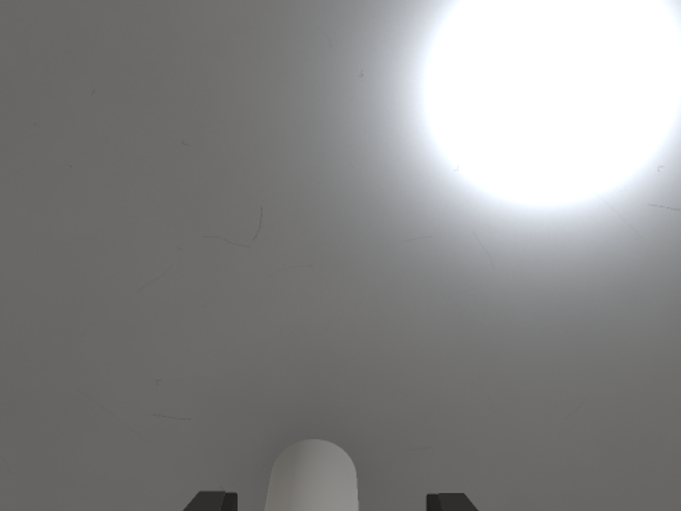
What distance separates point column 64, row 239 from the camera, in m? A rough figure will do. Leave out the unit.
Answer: 0.21
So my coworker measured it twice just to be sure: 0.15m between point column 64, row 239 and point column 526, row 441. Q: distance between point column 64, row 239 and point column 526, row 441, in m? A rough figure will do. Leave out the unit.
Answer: 0.15
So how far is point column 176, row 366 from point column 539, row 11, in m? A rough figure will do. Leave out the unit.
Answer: 0.14
